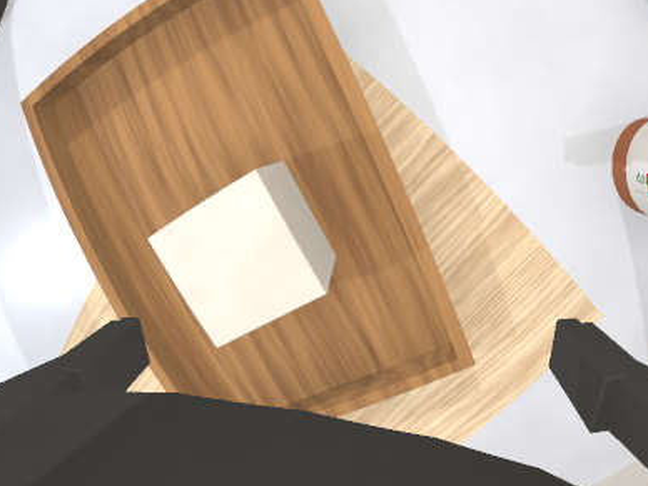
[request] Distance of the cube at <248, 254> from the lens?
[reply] 16.6 centimetres
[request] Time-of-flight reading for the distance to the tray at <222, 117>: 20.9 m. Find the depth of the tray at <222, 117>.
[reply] About 20.9 centimetres, going by the photo. Is 20.9 m a typo?
